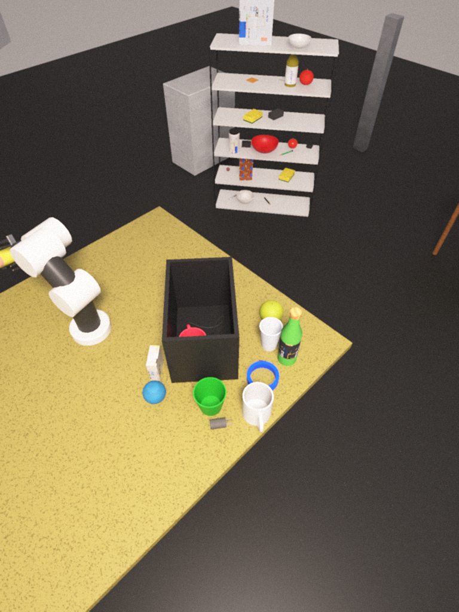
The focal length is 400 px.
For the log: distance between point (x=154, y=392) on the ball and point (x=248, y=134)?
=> 297.9 centimeters.
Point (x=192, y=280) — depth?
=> 128.7 centimeters.
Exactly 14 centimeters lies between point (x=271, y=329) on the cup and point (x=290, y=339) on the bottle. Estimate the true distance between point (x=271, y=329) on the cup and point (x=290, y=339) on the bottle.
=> 14 centimeters.
